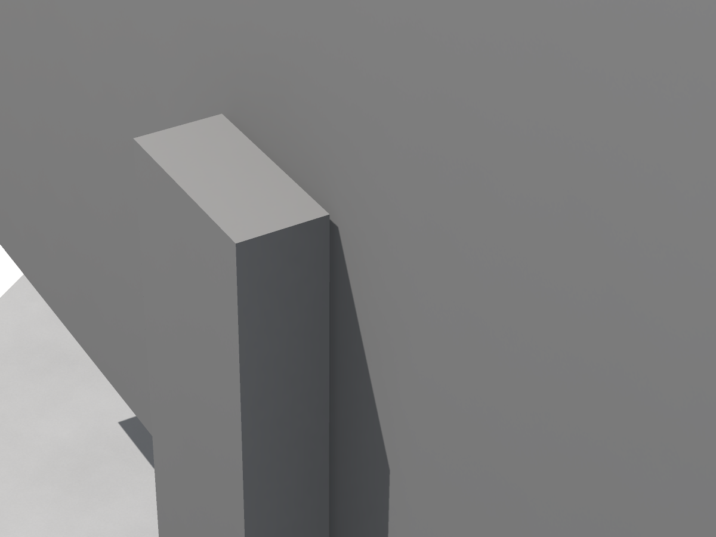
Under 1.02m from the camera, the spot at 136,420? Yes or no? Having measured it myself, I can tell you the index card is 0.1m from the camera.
yes
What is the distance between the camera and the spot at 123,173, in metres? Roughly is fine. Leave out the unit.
0.58
